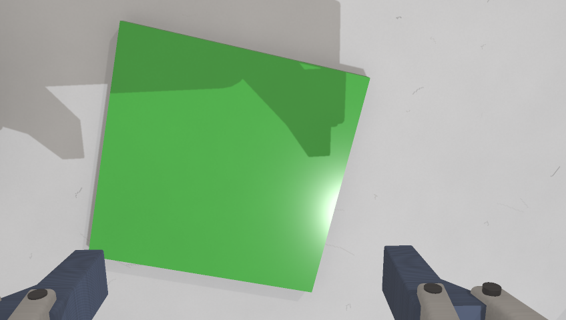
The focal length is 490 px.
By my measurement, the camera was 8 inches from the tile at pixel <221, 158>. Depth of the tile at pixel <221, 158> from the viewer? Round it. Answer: 8 inches.
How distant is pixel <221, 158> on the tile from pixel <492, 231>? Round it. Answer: 5 inches.
